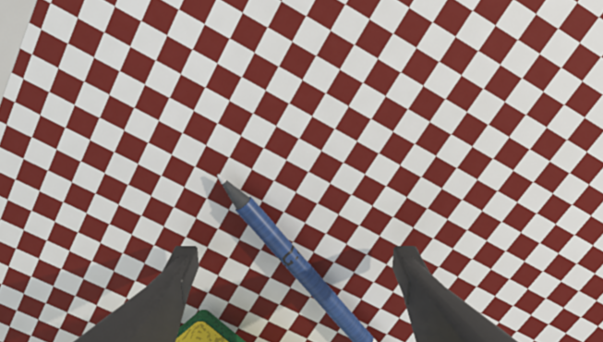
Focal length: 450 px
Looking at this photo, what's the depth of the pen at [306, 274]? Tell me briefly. Around 16 cm.
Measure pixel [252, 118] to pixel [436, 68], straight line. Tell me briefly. Just about 6.1 cm.
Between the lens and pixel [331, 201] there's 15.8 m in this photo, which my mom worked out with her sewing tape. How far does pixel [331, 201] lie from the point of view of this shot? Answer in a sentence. It looks closer to 15.8 cm, so I'd double-check that 15.8 m.
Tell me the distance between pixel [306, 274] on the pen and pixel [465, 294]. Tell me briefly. About 6.3 cm.
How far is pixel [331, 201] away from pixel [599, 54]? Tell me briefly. Roughly 9.7 cm in a straight line.
